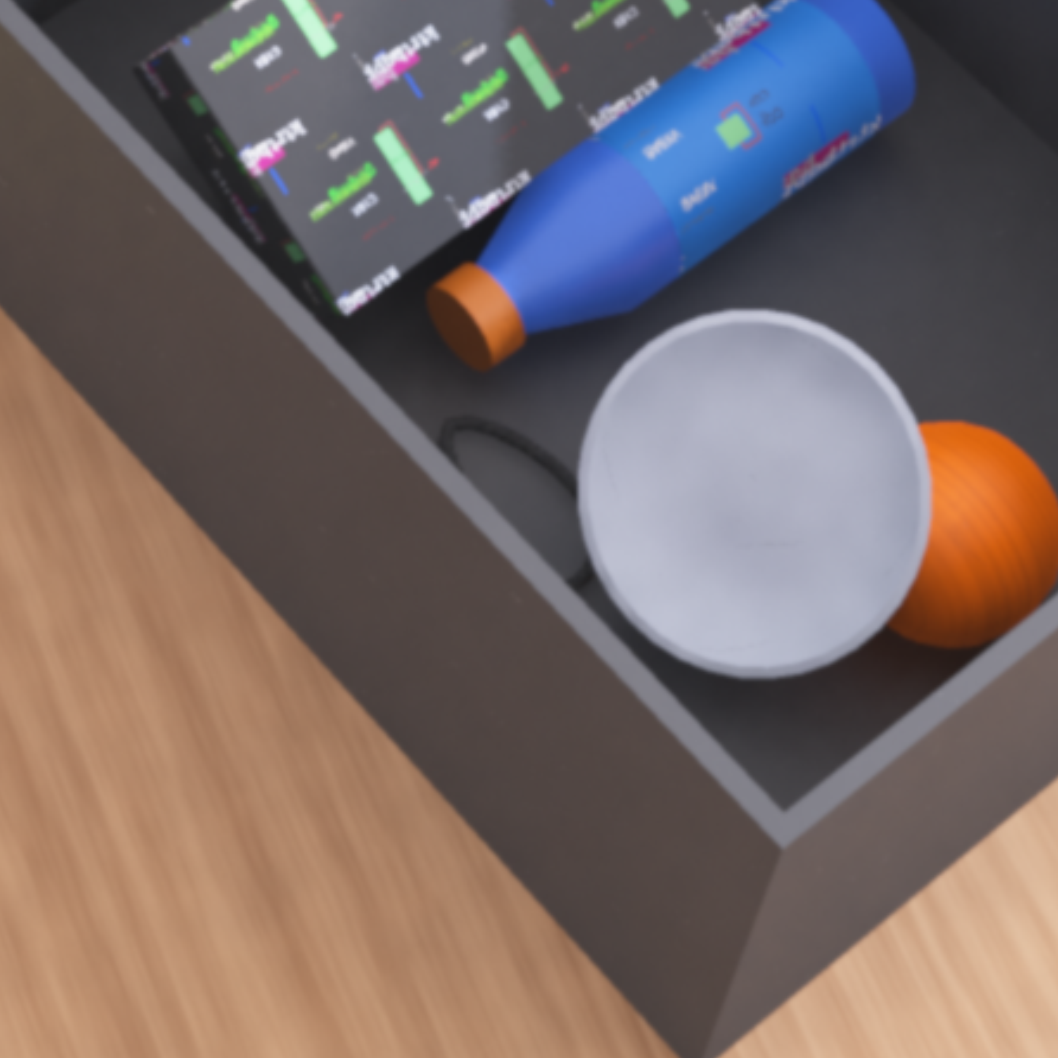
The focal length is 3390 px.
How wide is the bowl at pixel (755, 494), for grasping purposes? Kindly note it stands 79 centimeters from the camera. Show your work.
Depth ≈ 79.0 cm (as stated)
Edge pixels: (580, 494), (931, 494)
Size in the image = 931 − 580 = 351 px
True size = depth × size in the image ÷ focal length = 79.0 × 351 ÷ 3390 = 8.2 cm
